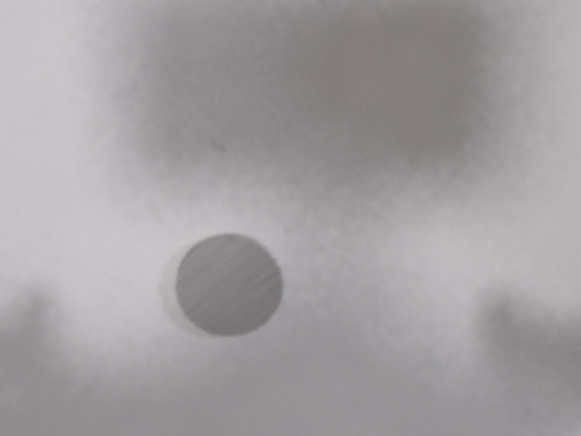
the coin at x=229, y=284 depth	6.6 inches
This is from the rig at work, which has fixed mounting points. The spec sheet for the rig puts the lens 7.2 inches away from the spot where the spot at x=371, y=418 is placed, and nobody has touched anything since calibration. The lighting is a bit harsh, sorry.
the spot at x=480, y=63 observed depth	6.2 inches
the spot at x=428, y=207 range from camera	6.6 inches
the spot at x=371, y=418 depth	7.2 inches
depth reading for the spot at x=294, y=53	6.1 inches
